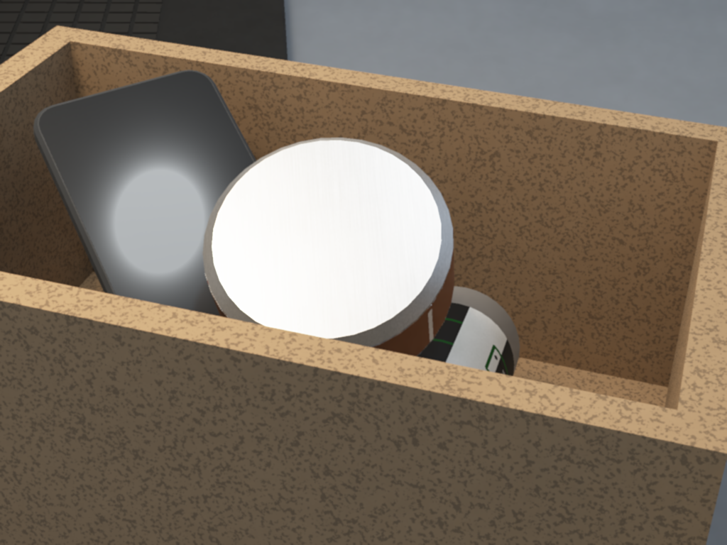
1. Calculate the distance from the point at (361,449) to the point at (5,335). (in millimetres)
113 mm
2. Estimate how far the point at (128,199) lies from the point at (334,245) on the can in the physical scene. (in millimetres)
91 mm
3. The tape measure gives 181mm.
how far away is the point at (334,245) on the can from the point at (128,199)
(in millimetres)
181 mm
